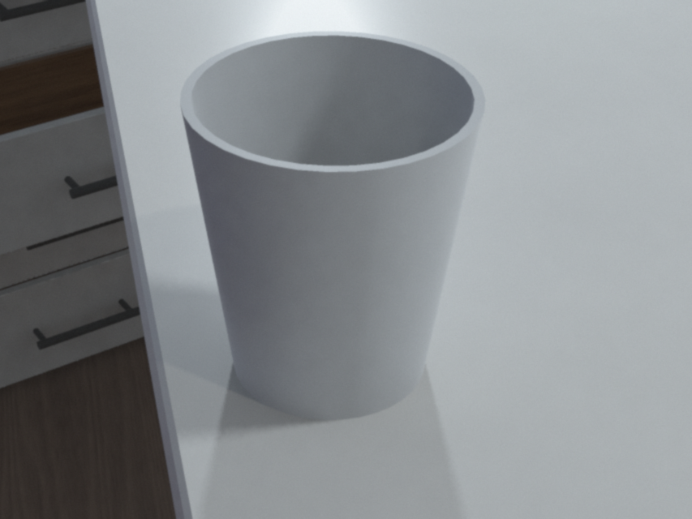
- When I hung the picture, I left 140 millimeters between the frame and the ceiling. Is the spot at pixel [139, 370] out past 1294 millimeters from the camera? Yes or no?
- yes
